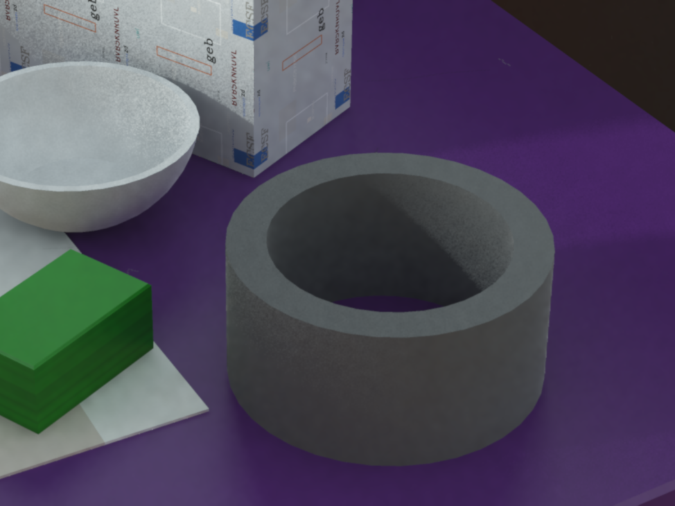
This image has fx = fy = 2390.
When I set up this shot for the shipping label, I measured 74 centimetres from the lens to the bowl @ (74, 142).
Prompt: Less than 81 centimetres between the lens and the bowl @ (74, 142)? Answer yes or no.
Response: yes

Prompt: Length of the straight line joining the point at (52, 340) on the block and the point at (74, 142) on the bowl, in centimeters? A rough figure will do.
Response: 13 centimetres

